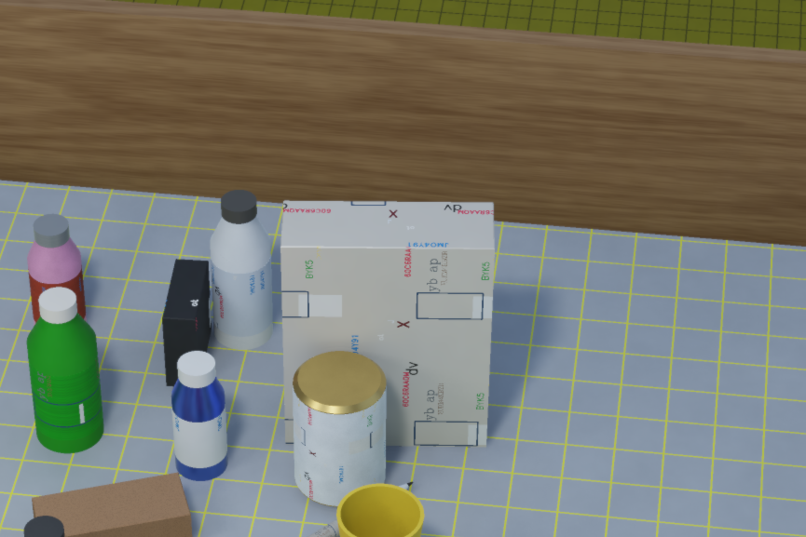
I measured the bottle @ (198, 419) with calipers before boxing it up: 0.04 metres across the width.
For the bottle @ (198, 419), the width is 0.04 metres.
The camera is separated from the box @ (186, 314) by 2.17 metres.
